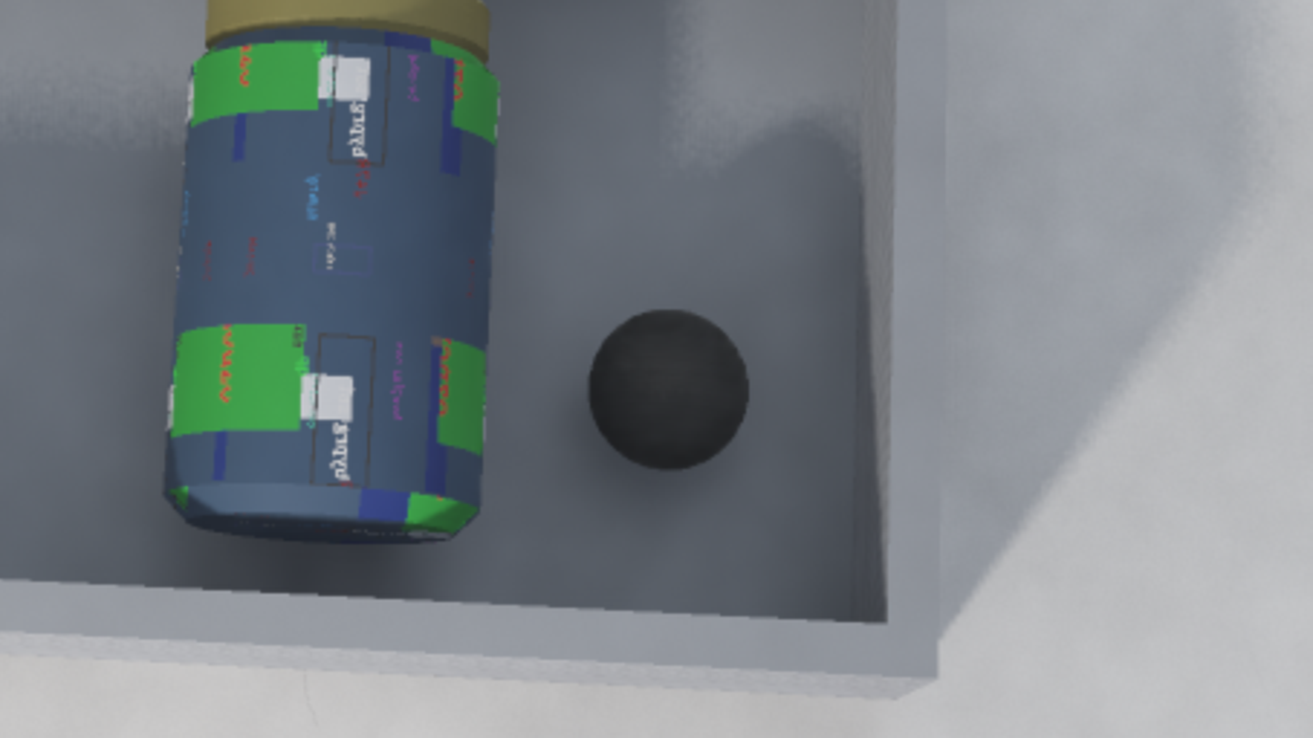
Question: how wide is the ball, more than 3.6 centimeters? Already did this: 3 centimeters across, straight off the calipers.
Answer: No.

